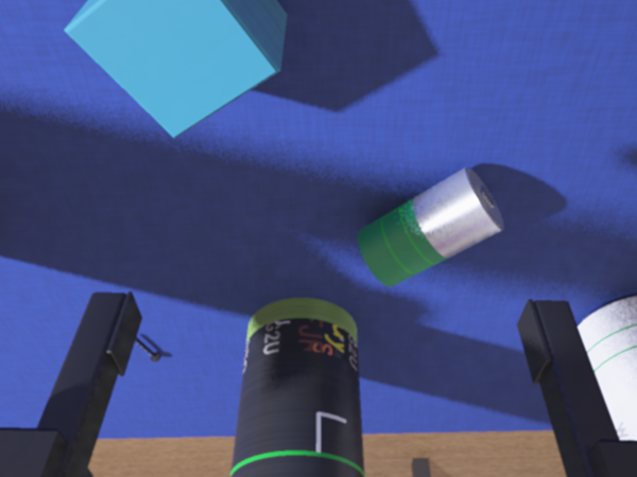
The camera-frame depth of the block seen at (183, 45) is 0.16 meters.
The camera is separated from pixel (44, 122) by 0.233 meters.
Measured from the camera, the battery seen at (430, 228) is 0.237 meters away.
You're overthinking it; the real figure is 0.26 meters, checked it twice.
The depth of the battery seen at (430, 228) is 0.26 meters.
